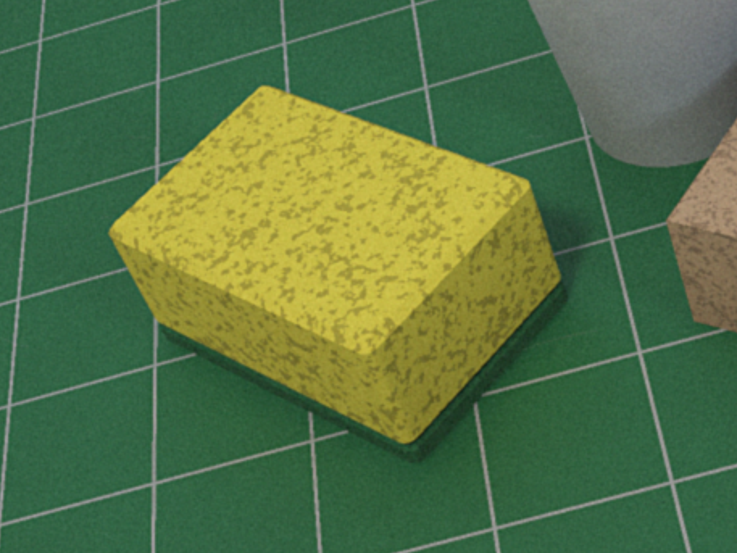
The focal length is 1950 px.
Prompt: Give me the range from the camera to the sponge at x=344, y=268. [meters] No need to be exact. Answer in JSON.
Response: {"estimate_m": 0.43}

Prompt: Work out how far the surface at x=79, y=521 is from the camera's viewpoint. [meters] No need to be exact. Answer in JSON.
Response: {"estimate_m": 0.45}

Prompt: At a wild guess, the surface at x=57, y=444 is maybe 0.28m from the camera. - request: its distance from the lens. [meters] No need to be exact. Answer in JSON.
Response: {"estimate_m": 0.47}

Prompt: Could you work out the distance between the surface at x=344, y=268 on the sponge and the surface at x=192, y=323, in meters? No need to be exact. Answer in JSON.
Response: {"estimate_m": 0.05}

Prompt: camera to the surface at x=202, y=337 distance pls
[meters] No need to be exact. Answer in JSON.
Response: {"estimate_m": 0.47}

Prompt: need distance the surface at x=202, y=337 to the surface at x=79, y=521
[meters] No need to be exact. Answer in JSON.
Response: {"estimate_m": 0.05}

